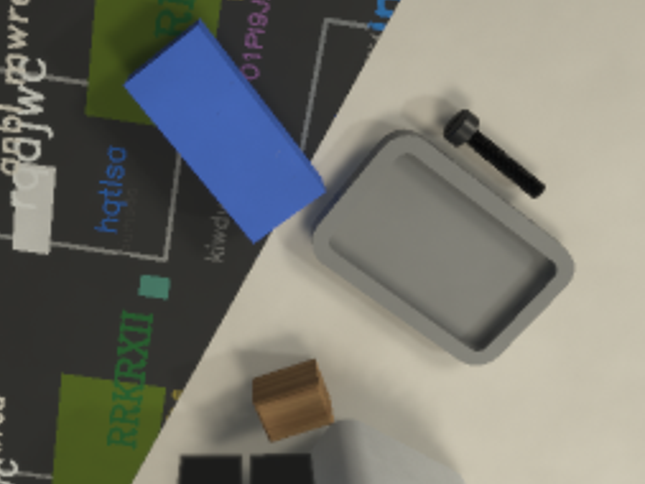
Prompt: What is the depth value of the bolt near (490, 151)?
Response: Somewhere near 397 mm.

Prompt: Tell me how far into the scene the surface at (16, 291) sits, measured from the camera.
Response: It's about 415 mm away.

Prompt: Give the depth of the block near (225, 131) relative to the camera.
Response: 375 mm from the camera.

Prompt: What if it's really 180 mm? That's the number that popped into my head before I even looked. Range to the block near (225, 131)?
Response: About 375 mm from the camera.

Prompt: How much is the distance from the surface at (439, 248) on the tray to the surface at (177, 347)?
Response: That's roughly 131 mm.

